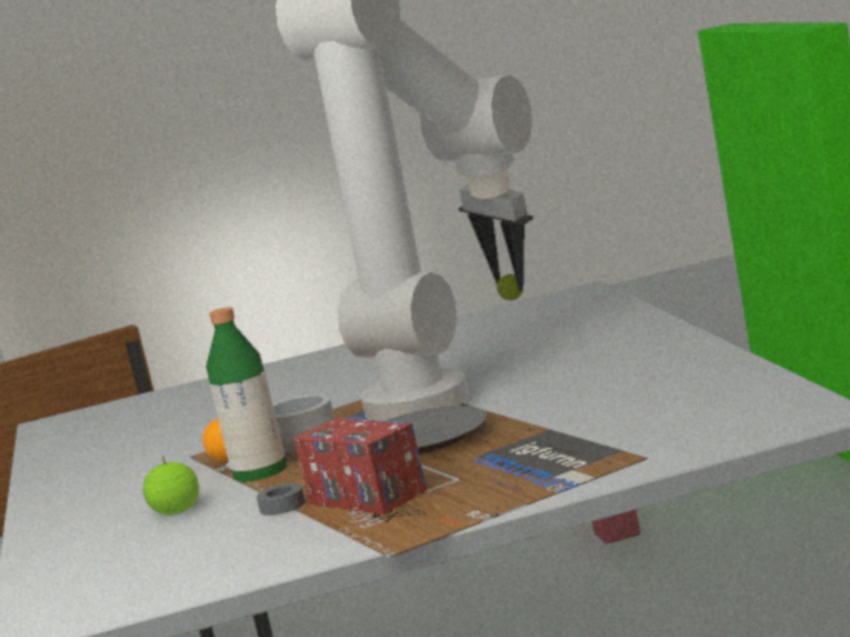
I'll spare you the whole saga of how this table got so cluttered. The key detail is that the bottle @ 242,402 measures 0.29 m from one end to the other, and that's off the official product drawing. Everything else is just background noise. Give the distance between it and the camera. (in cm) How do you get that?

Physical size ≈ 29.0 cm (as stated)
Edge pixels: (220, 310), (262, 478)
Apparent size = √((262 - 220)² + (478 - 310)²) = 173 px
Focal length ≈ 1680 px
Distance = focal length × physical size / apparent size = 1680 × 29.0 / 173 = 281.6 cm
